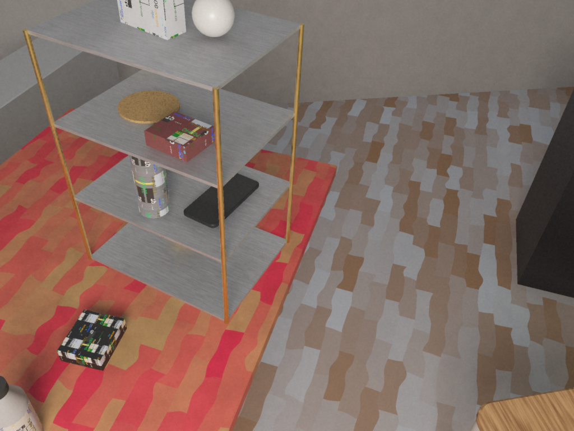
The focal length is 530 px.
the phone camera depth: 94.5 cm
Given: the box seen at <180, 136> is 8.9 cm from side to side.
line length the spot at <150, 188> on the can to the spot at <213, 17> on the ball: 29.6 cm
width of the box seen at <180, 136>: 8.9 cm
